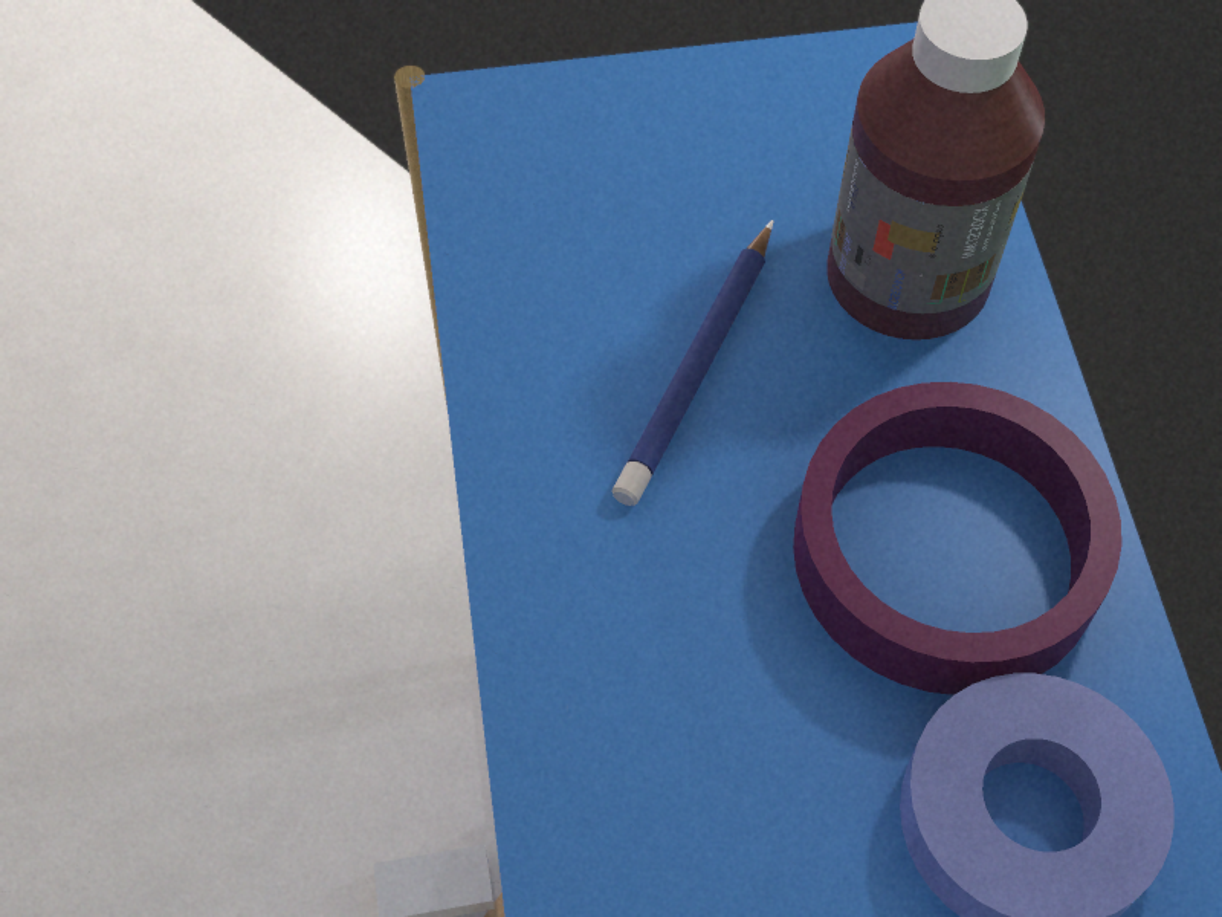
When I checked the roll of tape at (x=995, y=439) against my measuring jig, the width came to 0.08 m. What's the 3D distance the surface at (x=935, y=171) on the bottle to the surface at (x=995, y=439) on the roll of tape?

approx. 0.08 m

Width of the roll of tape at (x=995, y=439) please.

0.08 m

